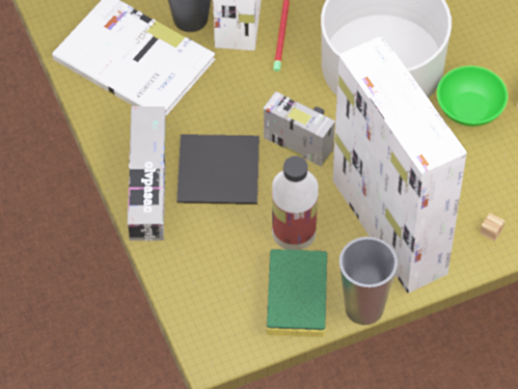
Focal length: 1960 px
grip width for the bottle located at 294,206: 0.05 meters.
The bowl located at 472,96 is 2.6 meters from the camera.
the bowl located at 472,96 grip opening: 0.09 meters.
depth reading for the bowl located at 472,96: 2.6 meters.
